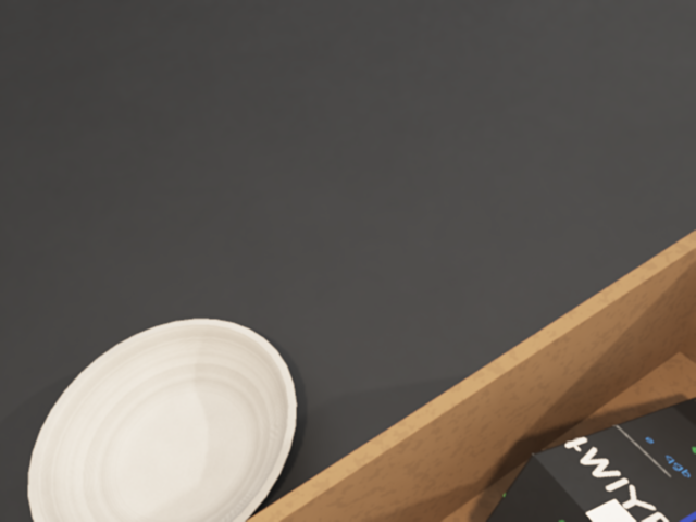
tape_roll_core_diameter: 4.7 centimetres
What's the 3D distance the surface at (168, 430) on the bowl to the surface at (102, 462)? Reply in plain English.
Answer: In the real scene, the surface at (168, 430) on the bowl and the surface at (102, 462) are separated by 2.9 centimetres, point to point.
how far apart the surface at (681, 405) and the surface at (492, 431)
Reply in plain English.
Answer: The surface at (681, 405) and the surface at (492, 431) are 5.9 centimetres apart.
